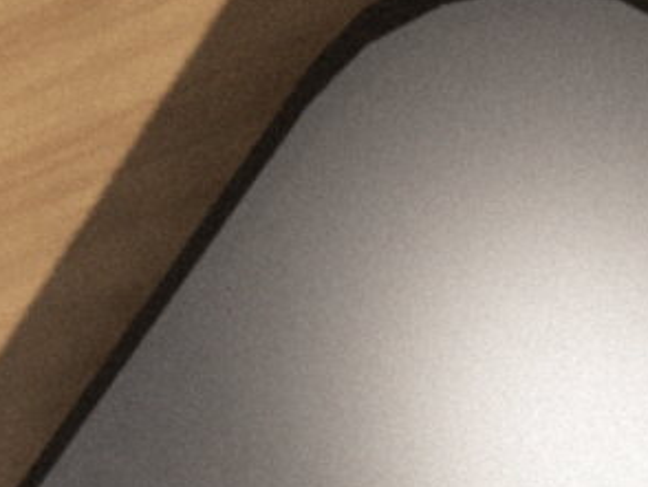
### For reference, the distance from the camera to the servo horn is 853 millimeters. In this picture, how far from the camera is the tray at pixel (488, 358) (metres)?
0.151 m

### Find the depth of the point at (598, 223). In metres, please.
0.142 m

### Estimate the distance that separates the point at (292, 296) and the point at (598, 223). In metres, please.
0.041 m

